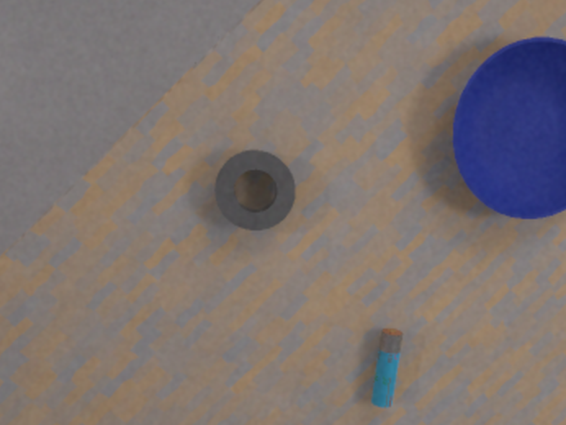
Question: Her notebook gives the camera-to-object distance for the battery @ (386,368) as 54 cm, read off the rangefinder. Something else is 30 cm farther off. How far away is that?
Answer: 84 cm

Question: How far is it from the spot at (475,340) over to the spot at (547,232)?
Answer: approximately 13.9 cm

